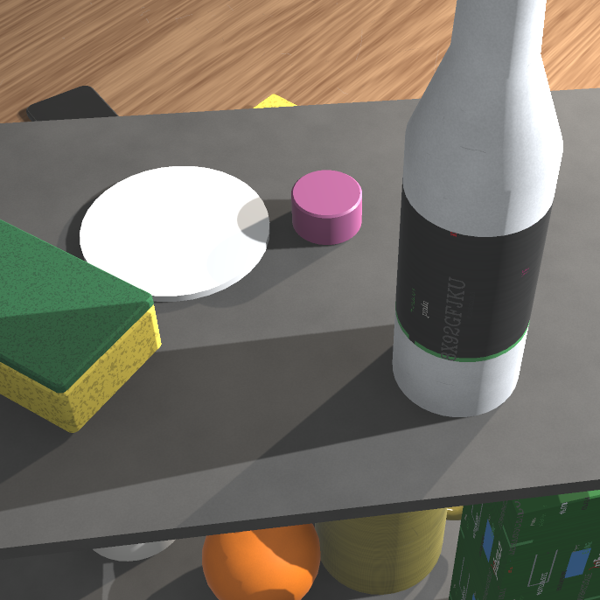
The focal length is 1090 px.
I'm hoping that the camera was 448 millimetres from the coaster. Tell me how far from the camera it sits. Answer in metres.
0.557 m
